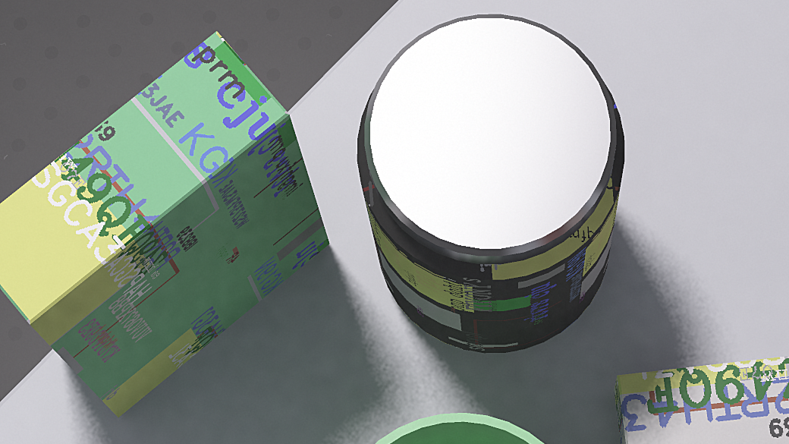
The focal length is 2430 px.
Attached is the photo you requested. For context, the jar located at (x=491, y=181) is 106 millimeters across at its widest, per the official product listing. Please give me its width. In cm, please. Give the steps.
Actual span = 10.6 cm (given)
So the width is 10.6 cm.
